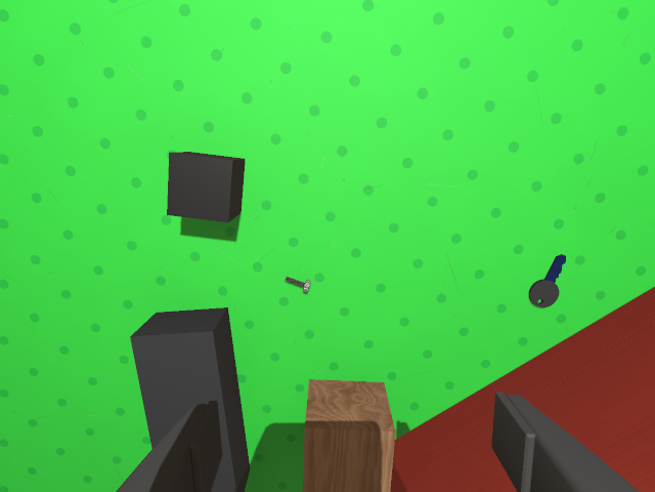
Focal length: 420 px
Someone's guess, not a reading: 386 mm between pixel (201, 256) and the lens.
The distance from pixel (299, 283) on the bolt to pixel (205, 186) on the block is 99 mm.
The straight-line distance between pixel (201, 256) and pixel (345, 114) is 147 mm.
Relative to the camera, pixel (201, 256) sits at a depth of 313 mm.
